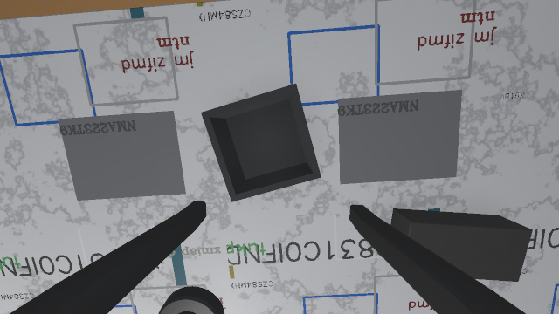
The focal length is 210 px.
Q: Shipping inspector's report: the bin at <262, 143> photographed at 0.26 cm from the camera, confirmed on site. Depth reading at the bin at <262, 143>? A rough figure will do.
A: It looks closer to 0.26 m, so I'd double-check that 0.26 cm.
